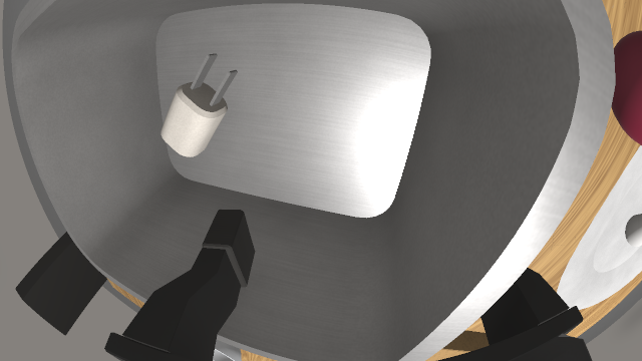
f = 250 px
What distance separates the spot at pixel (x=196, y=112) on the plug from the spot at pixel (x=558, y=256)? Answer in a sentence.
That's roughly 9.8 inches.
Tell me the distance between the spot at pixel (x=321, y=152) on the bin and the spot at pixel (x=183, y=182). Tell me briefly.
Straight line: 3.6 inches.
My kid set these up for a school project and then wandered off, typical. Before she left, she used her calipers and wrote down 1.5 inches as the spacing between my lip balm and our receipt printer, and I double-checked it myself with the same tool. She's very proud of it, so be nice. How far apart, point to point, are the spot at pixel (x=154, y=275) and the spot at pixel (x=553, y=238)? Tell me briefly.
9.1 inches or so.
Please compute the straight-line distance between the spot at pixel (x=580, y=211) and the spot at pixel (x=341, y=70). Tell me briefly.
Somewhere around 7 inches.
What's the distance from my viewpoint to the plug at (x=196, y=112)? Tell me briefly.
Approximately 3.6 inches.
